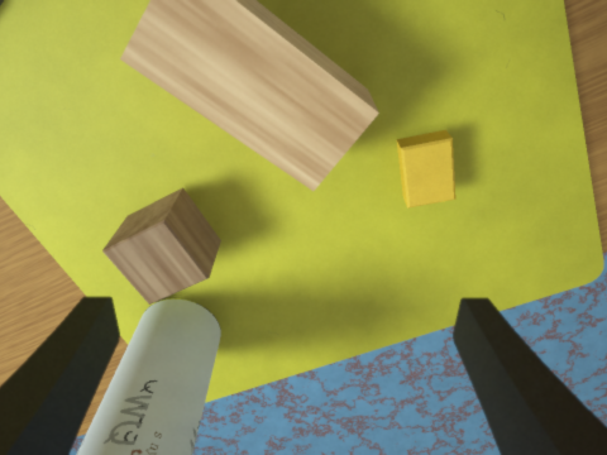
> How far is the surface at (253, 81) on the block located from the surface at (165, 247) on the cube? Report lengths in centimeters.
9.6 cm.
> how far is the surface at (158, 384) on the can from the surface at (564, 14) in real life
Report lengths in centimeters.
26.5 cm.
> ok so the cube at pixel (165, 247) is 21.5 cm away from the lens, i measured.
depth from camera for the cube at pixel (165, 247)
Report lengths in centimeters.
21.5 cm.
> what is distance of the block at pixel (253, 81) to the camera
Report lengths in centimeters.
17.5 cm.
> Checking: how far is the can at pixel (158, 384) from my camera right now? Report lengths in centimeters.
21.8 cm.
